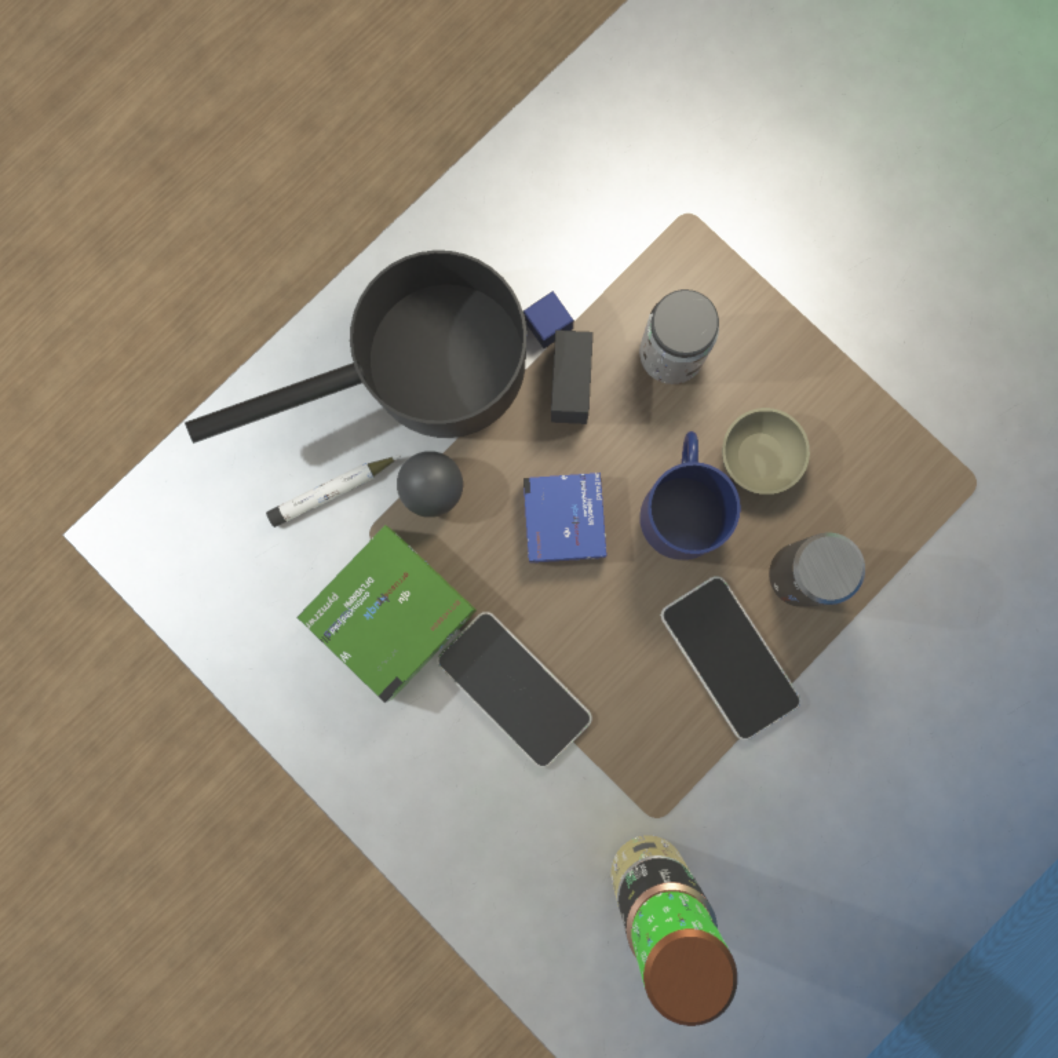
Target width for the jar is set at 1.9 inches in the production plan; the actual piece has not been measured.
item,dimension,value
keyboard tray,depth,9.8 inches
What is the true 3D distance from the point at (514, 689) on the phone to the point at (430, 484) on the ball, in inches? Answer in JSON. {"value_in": 8.8}
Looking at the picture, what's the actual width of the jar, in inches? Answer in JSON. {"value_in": 2.6}
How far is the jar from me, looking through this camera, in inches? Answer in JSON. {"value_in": 41.3}
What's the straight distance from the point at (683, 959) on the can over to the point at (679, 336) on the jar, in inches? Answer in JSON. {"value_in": 21.6}
